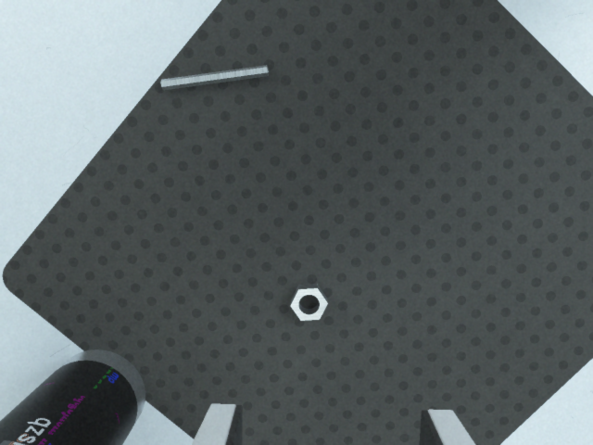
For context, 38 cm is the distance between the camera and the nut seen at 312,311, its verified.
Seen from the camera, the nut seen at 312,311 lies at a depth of 38 cm.
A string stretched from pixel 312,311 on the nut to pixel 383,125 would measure 16 cm.
